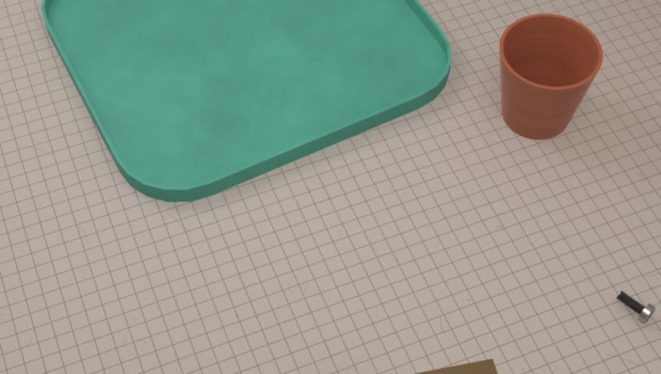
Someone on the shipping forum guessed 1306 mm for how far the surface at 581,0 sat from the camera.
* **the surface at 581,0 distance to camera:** 988 mm
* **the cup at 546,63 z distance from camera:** 902 mm
